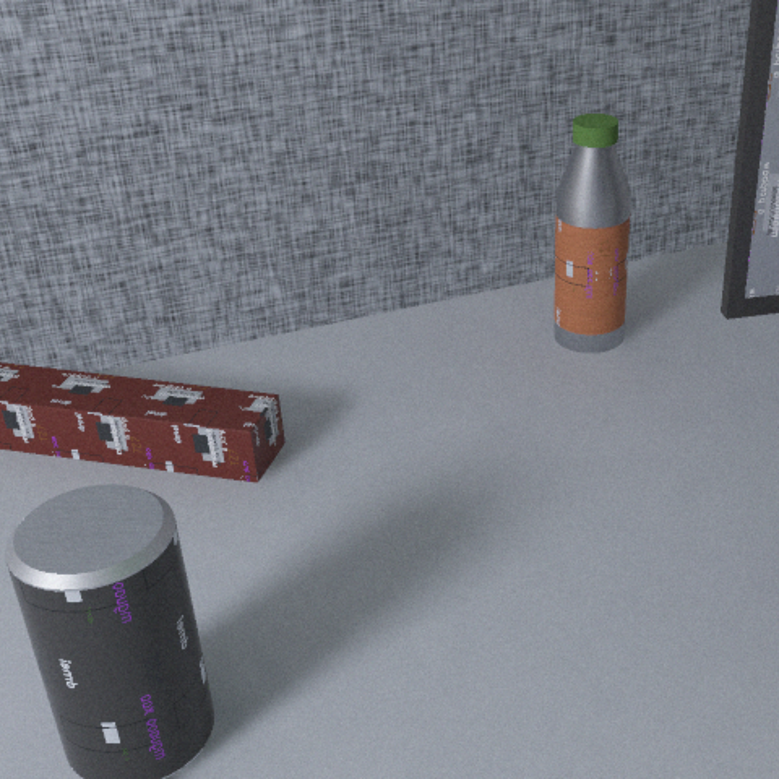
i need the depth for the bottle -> Roughly 30.8 inches.
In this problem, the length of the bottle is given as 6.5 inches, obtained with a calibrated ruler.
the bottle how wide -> Roughly 1.9 inches.
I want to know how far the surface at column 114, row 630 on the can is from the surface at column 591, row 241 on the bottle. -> Roughly 16.9 inches.
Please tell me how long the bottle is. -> 6.5 inches.
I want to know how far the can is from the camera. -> Roughly 18 inches.
